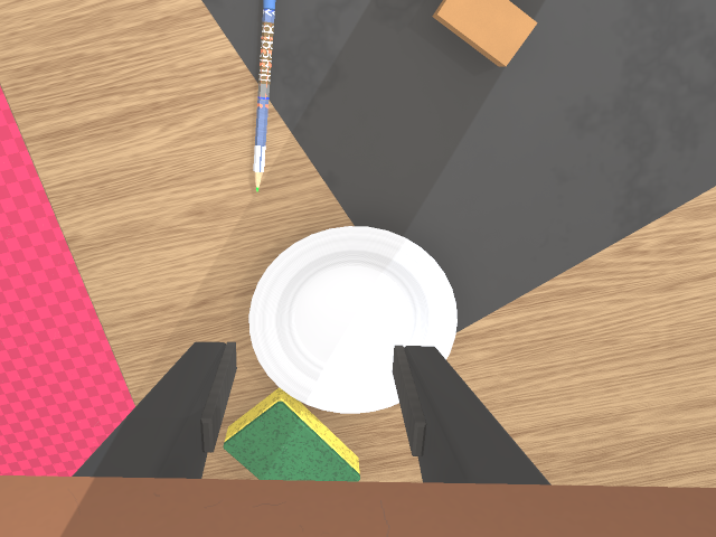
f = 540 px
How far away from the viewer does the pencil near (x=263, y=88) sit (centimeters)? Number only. 37.7
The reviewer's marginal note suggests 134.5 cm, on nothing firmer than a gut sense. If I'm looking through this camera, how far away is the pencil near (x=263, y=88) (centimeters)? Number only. 37.7
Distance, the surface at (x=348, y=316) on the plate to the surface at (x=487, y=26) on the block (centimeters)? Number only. 23.7
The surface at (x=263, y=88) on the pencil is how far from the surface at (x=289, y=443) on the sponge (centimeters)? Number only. 29
